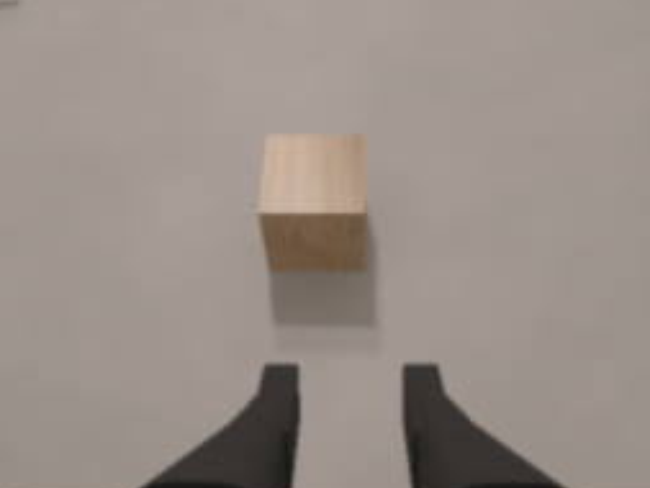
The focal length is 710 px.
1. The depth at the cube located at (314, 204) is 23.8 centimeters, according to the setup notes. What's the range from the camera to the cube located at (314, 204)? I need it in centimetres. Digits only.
23.8
